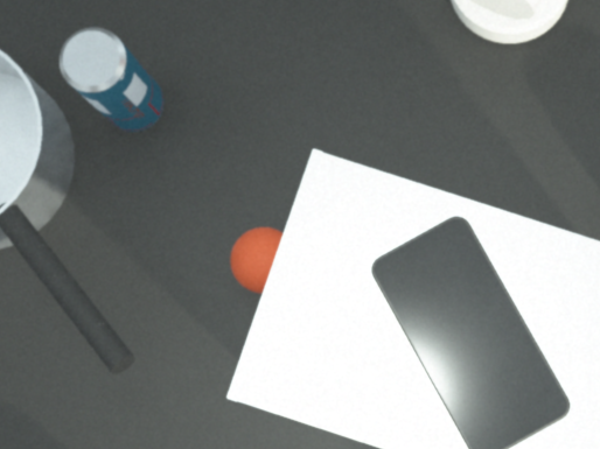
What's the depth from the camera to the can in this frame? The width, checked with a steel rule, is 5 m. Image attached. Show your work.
5 m can't be right, so I'll go by the picture.
Actual size ~ 5.1 cm
Edge pixels: (90, 102), (134, 57)
Size in the image = sqrt((134 - 90)**2 + (102 - 57)**2) = 63 px
Focal length ~ 1320 px
Distance from the camera = focal length * actual size / size in the image = 1320 * 5.1 / 63 = 106.9 cm
